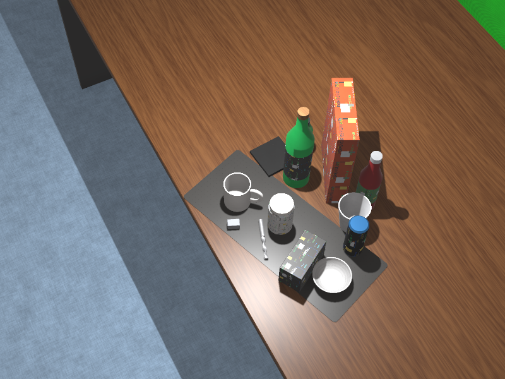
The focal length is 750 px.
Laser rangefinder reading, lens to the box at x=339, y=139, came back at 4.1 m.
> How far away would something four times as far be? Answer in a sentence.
That would be 16.4 m.
